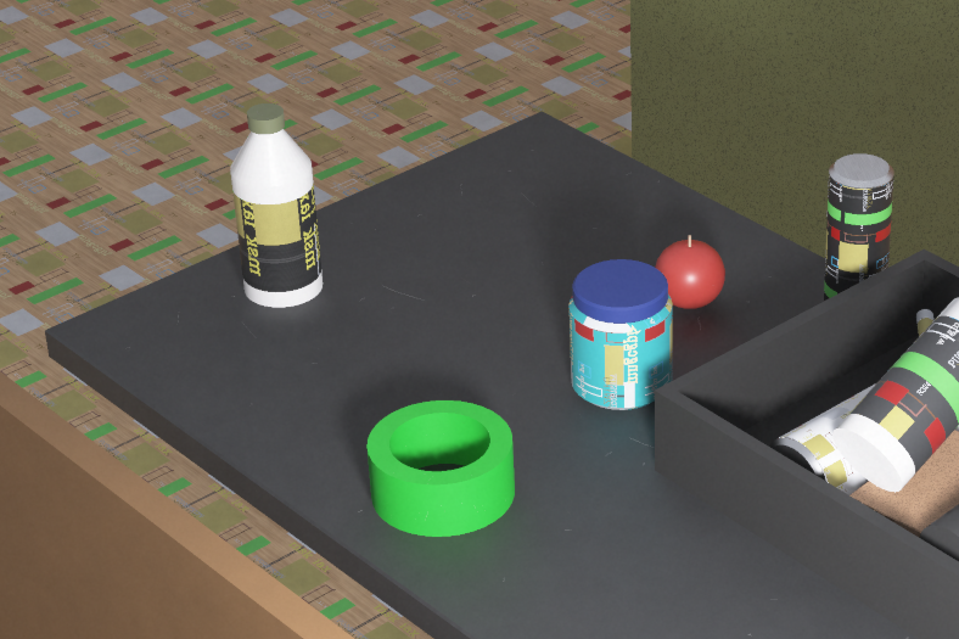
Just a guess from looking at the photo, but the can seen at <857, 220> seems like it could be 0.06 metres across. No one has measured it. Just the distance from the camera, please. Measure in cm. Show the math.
Real size ~ 5.2 cm
Edges: (827, 226), (890, 229)
Size in the image = sqrt((890 - 827)**2 + (229 - 226)**2) = 63 px
Focal length ~ 2550 px
Depth = focal length * real size / size in the image = 2550 * 5.2 / 63 = 210.5 cm
